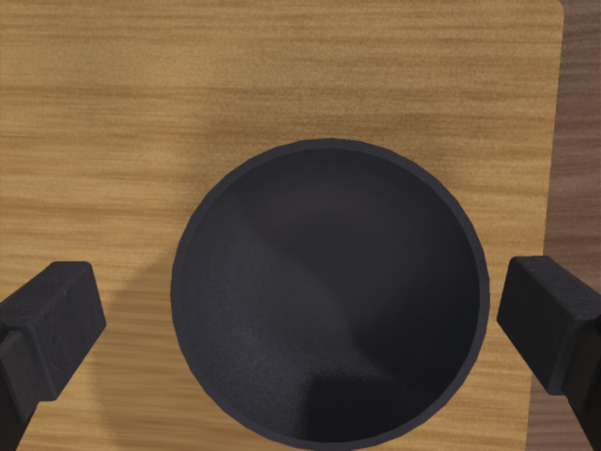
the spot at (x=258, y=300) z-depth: 15.2 centimeters
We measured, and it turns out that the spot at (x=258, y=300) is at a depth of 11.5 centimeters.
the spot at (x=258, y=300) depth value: 11.5 centimeters
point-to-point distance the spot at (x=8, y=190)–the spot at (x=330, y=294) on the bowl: 9.9 centimeters
